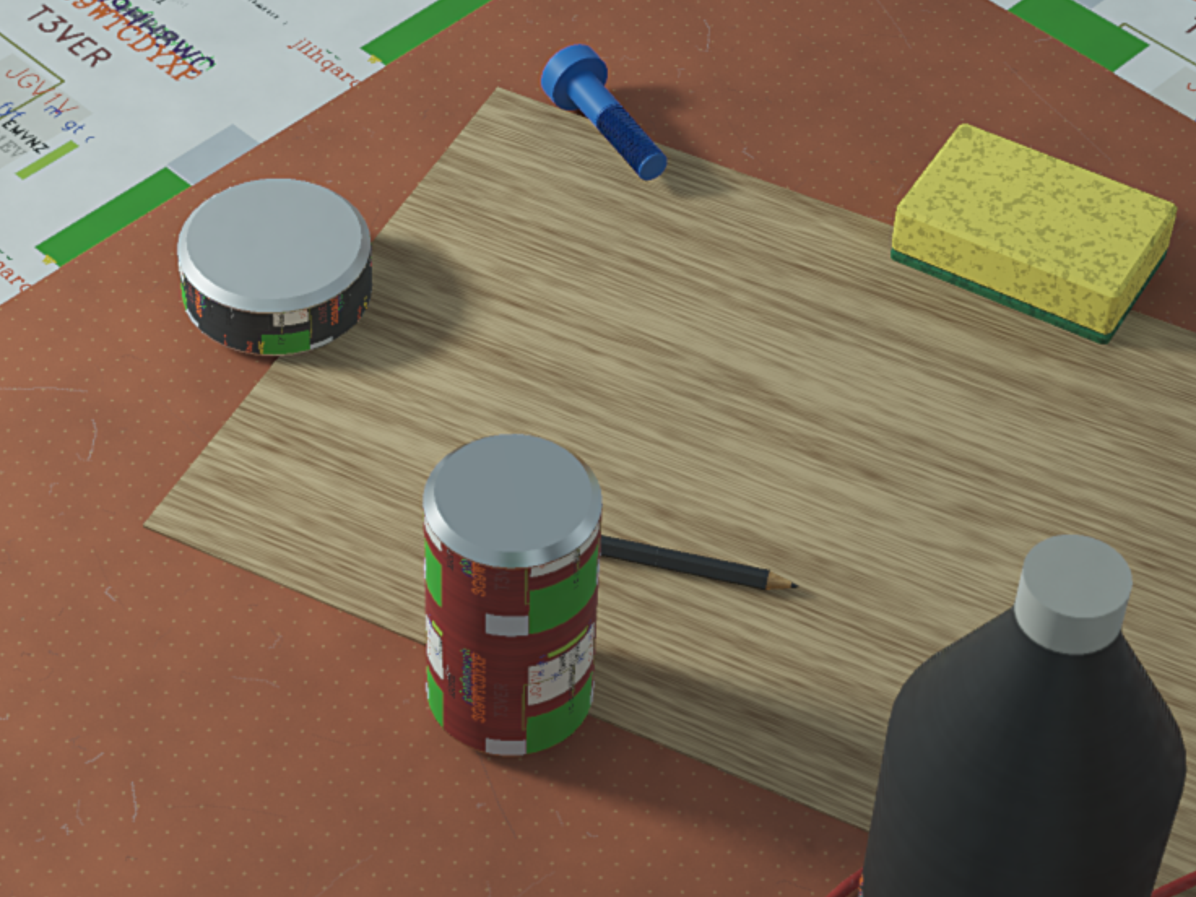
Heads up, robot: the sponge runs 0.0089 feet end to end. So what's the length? It looks closer to 0.4 feet, so I'd double-check that 0.0089 feet.
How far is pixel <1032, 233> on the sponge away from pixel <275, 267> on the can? Roughly 1.1 feet.
